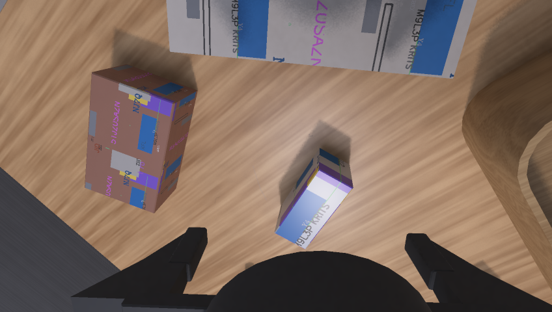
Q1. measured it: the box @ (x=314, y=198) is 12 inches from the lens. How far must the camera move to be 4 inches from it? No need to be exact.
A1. 8 inches.

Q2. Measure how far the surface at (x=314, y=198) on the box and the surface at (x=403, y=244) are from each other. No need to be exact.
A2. Approximately 6 inches.

